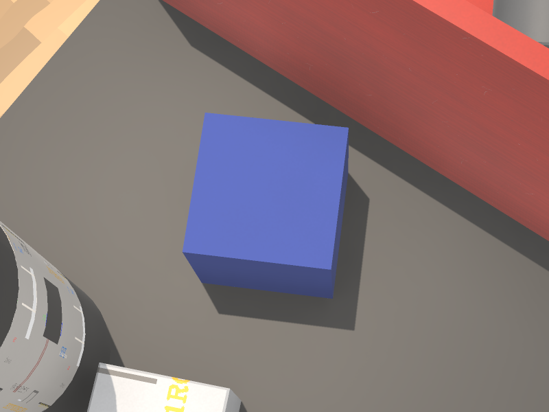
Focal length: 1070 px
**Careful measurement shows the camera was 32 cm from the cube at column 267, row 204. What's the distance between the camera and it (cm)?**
Relative to the camera, the cube at column 267, row 204 sits at a depth of 32 cm.

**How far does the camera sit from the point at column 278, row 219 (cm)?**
Seen from the camera, the point at column 278, row 219 lies at a depth of 31.9 cm.

